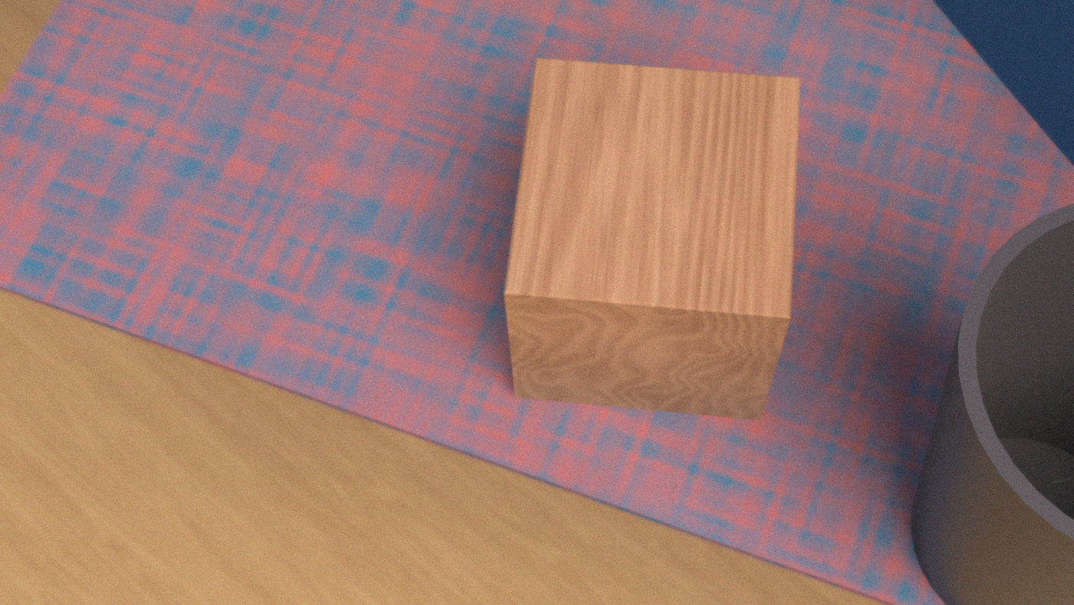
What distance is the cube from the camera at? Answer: roughly 30.1 centimeters
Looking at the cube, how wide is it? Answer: roughly 5.7 centimeters
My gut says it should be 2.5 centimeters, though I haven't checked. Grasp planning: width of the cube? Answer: roughly 5.7 centimeters
